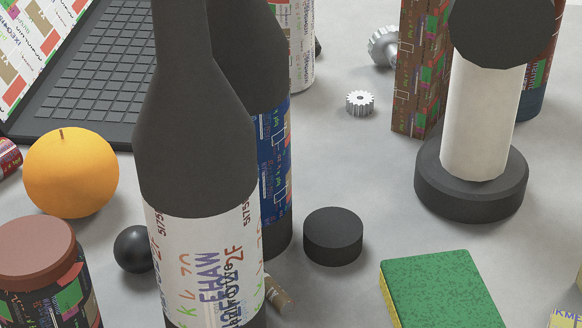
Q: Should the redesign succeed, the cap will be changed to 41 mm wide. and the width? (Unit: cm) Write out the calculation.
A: Distance from the camera: about 62.4 cm
Edge pixels: (303, 236), (362, 236)
Apparent span = 362 - 303 = 59 px
Focal length: about 760 px
True span = distance from the camera * apparent span / focal length = 62.4 * 59 / 760 = 4.8 cm
